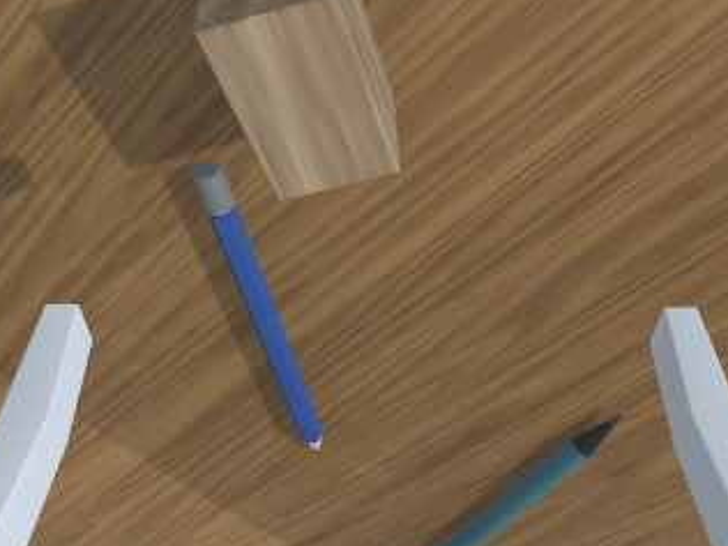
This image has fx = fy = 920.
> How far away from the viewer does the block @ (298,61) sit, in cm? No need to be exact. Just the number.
18
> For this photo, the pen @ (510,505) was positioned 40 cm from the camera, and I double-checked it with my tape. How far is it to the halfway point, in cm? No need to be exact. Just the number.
20
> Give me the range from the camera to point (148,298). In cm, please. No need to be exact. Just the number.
31
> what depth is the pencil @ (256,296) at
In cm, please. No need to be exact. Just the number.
29
